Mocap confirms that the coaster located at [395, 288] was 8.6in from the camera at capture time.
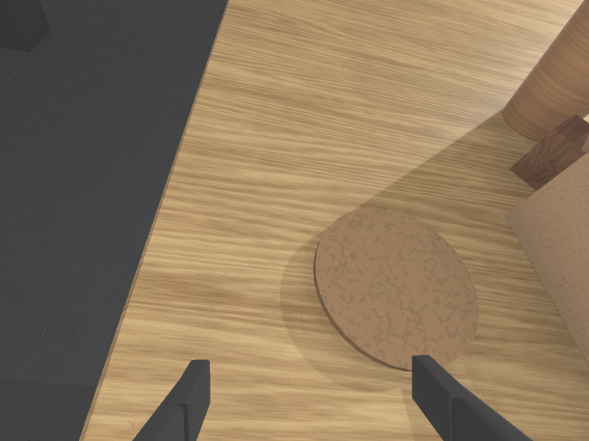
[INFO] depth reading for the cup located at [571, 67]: 12.1in
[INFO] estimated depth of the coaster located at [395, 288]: 8.6in
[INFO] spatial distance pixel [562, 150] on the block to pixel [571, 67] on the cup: 3.3in
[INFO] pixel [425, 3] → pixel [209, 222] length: 21in
